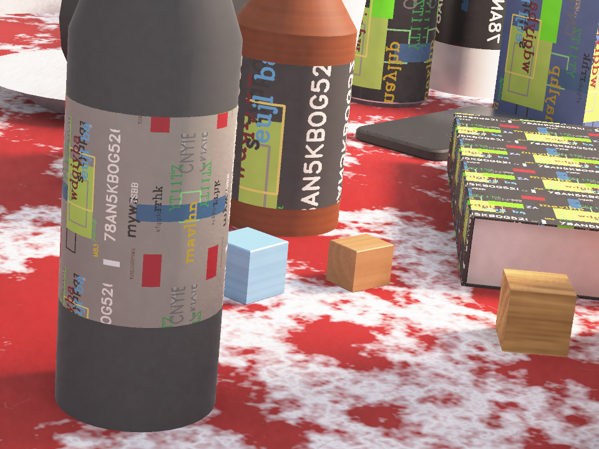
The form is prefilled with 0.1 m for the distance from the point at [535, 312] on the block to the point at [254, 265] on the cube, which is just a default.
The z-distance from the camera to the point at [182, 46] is 0.441 m.
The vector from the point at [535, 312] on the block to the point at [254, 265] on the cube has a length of 0.126 m.
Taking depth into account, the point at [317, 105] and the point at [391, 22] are 0.344 m apart.
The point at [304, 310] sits 0.61 m from the camera.
